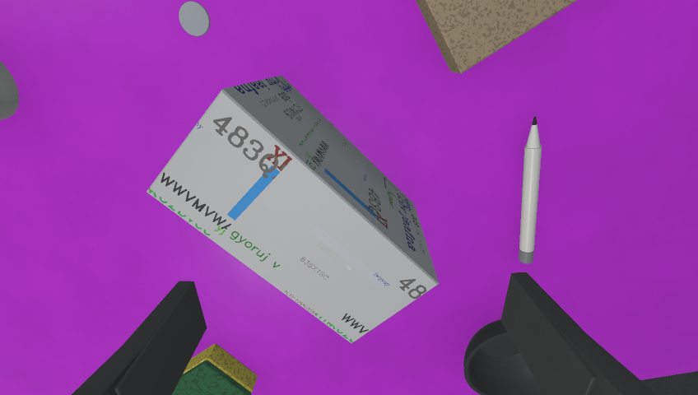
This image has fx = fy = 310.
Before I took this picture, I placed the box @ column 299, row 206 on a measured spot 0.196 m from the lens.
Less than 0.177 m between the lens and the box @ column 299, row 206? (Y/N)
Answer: N
